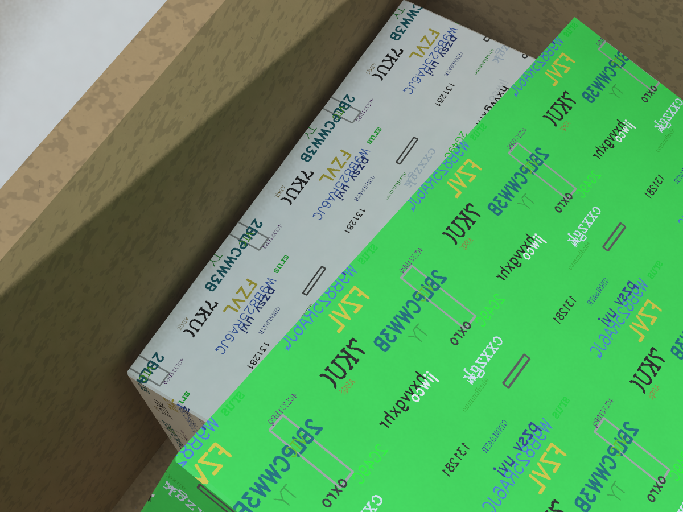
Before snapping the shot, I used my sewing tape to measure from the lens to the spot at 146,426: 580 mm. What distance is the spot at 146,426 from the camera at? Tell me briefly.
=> 580 mm, as you mentioned.
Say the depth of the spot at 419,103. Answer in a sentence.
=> It's 546 mm away.
